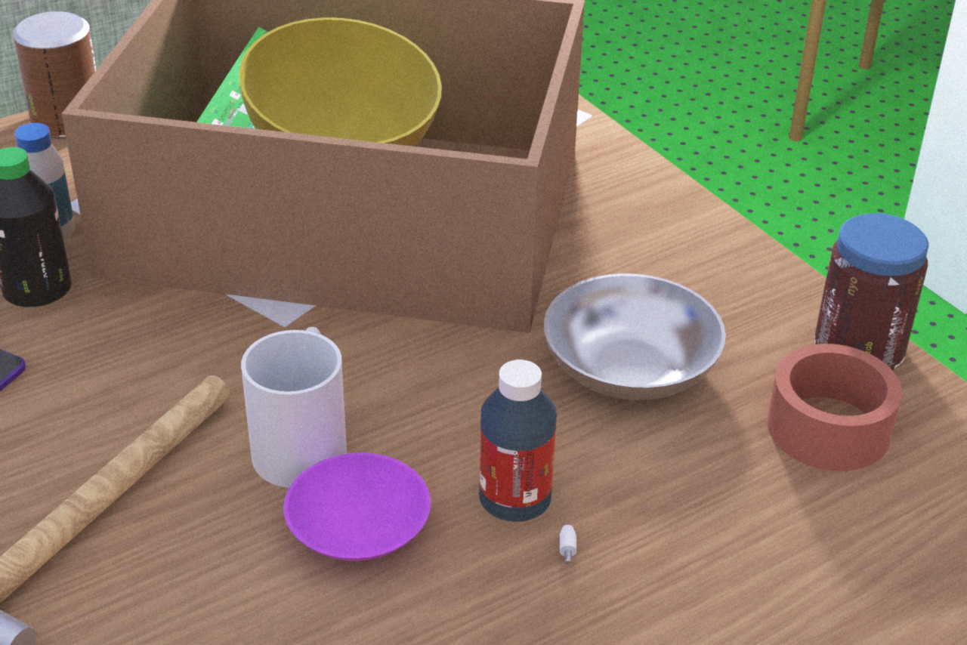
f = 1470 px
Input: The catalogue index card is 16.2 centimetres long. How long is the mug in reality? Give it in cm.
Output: 10.7 centimetres.
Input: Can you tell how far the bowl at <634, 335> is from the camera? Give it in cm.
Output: 127.1 centimetres.
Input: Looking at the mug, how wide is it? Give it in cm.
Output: 7.2 centimetres.
